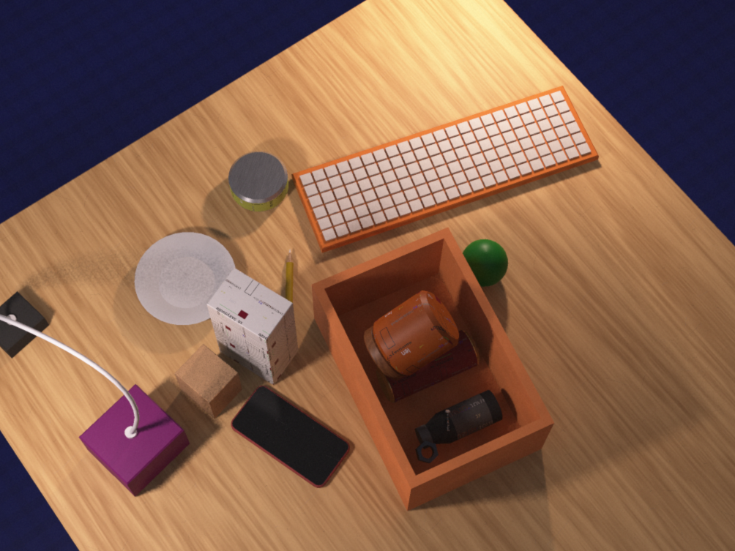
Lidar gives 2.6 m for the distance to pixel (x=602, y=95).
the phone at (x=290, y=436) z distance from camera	1.5 m
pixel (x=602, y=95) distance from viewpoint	2.6 m
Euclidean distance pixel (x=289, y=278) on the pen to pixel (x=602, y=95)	1.2 m
